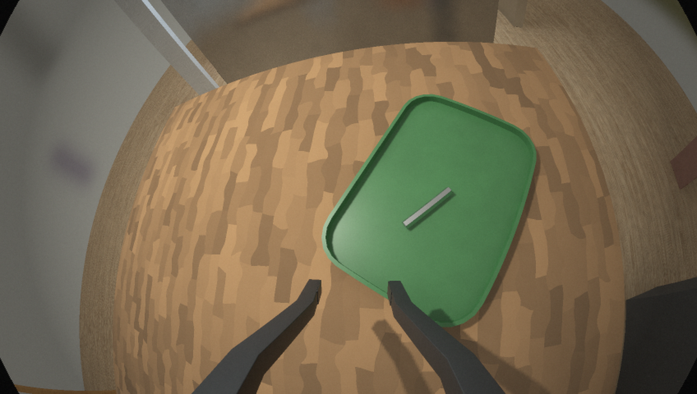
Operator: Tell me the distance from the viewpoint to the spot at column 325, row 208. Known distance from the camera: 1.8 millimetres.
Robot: 1.8 millimetres can't be right. It looks like about 256 millimetres.
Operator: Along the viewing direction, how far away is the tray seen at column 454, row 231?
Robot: 208 millimetres
